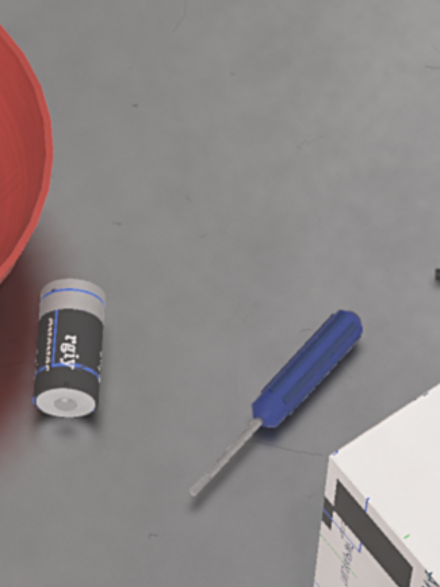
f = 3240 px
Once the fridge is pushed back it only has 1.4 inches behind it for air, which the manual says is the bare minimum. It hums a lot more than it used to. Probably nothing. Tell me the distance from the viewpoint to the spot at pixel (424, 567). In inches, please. Roughly 42.7 inches
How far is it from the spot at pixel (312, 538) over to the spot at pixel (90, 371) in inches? Roughly 4.3 inches
